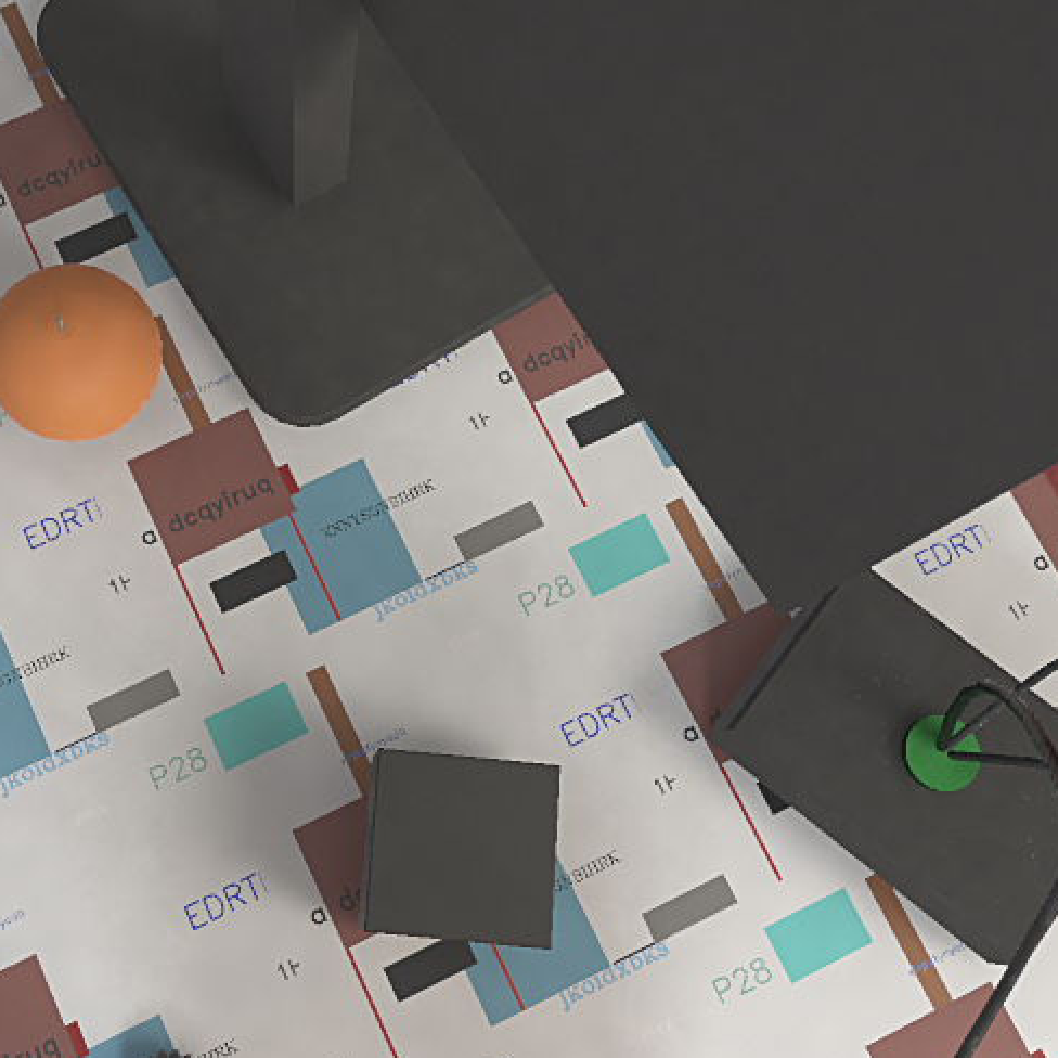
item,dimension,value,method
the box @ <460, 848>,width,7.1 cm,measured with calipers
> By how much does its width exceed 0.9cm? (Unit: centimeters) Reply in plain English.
It works out to 6.2cm.
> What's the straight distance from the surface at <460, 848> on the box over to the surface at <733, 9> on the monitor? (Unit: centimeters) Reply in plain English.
From the surface at <460, 848> on the box to the surface at <733, 9> on the monitor it is 36.9cm.
